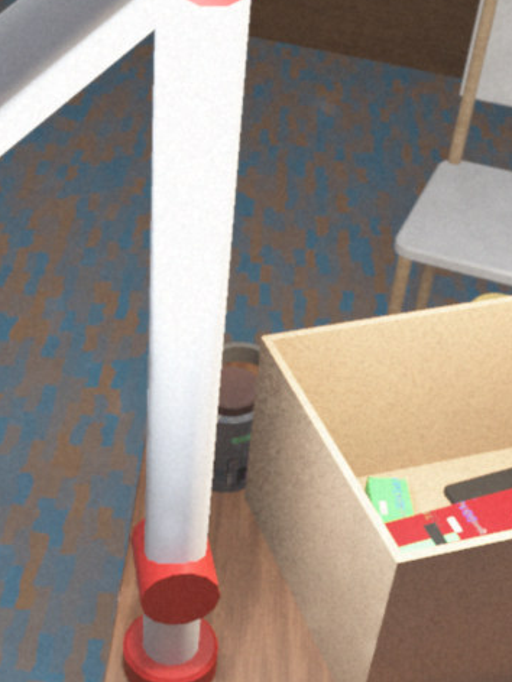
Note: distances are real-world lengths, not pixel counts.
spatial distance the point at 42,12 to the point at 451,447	0.82 m
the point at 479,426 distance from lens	1.23 m
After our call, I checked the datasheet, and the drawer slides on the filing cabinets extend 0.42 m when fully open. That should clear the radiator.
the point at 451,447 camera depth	1.23 m
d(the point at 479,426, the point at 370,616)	0.4 m
